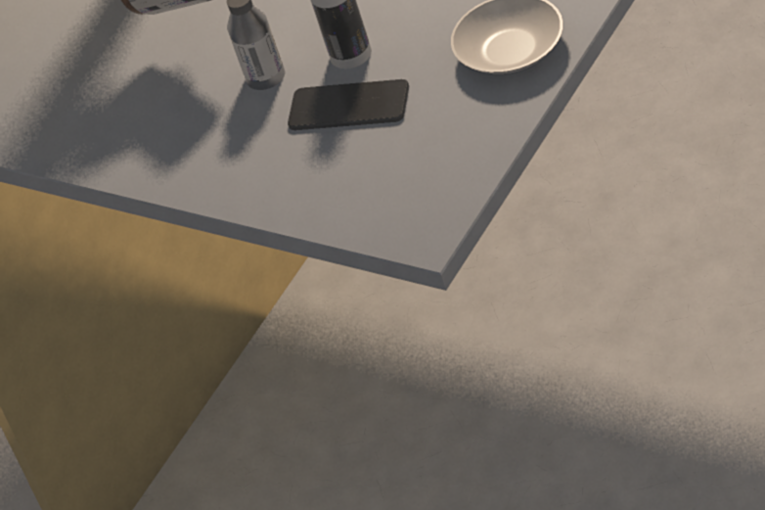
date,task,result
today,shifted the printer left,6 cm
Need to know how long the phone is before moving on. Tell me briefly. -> The true length of the phone, not its pixel size, is 15 cm.
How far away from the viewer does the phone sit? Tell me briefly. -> The depth of the phone is 354 cm.
